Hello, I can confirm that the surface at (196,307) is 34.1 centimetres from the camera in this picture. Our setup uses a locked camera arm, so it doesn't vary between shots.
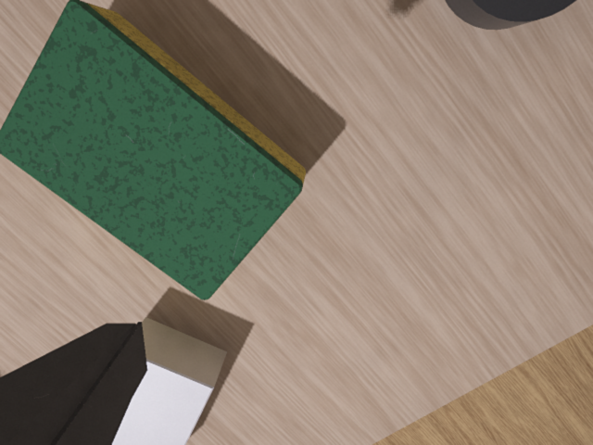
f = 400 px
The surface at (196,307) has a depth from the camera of 34.1 centimetres.
